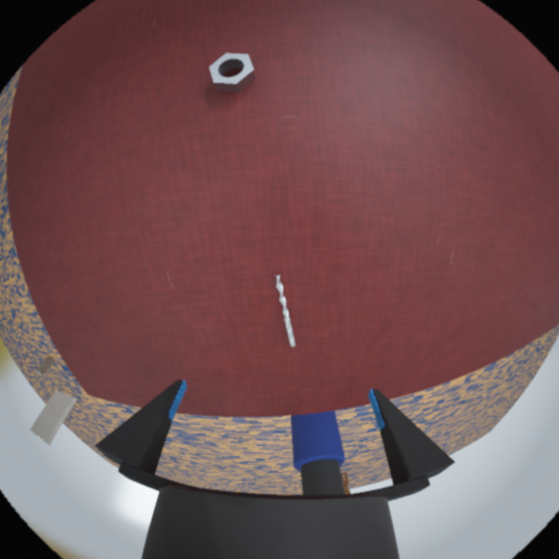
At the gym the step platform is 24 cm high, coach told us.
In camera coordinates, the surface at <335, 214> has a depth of 13.9 cm.
